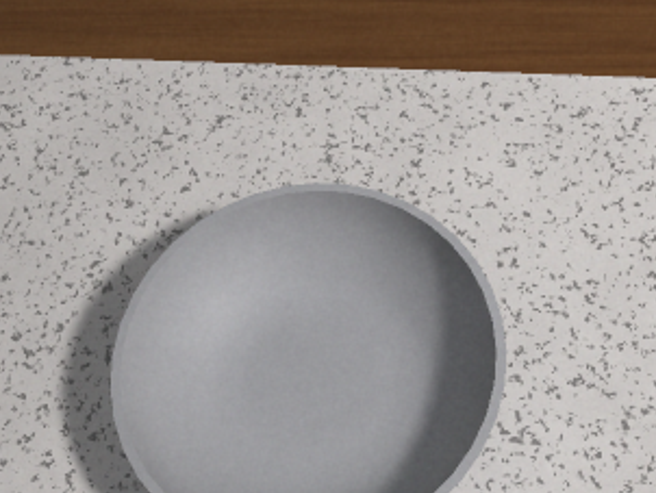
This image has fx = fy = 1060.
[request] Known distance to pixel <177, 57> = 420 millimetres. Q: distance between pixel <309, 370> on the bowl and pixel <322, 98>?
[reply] 111 millimetres
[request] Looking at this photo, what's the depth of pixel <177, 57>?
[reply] 420 millimetres
